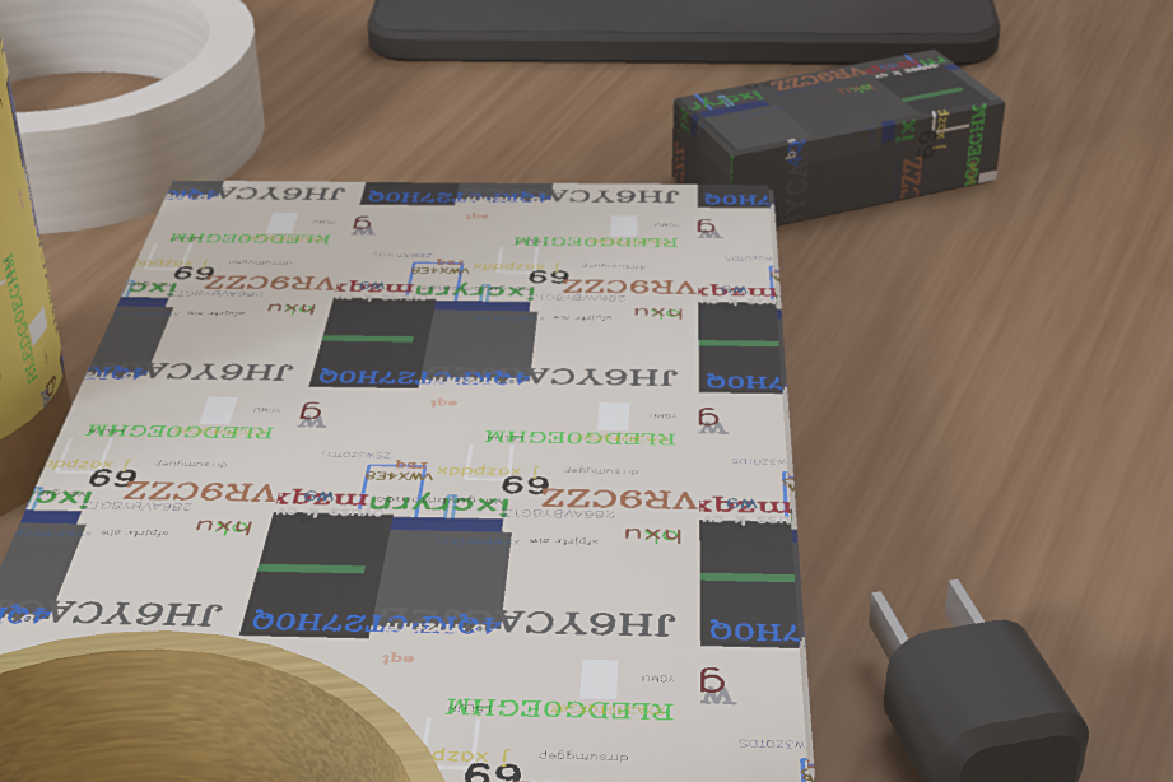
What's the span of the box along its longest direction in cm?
7.3 centimeters
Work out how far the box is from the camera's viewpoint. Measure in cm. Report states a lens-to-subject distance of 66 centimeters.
66 centimeters
